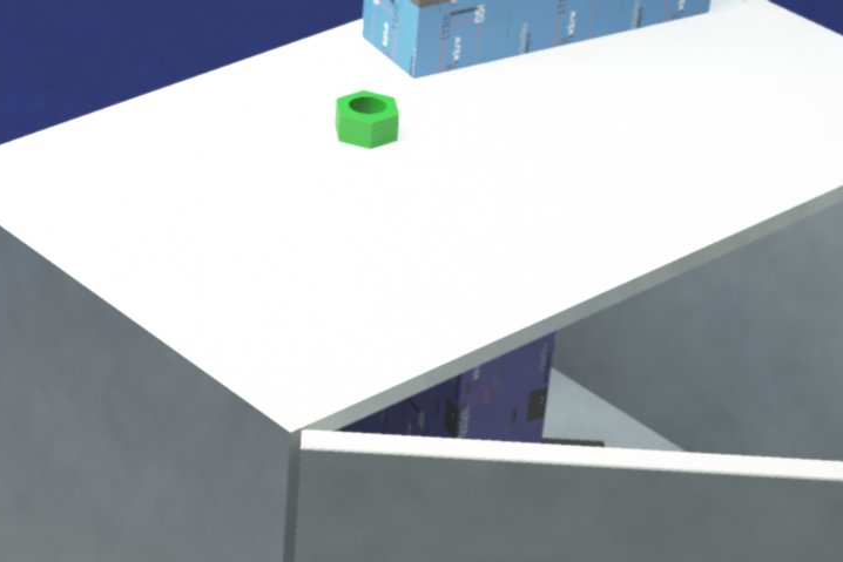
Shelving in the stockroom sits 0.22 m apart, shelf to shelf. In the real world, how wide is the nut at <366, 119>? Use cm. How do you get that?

Distance ~ 137.1 cm
Endpoints: (335, 117), (398, 122)
Span in pixels = sqrt((398 - 335)**2 + (122 - 117)**2) = 63 px
Focal length ~ 2600 px
Actual span = distance * span in pixels / focal length = 137.1 * 63 / 2600 = 3.3 cm
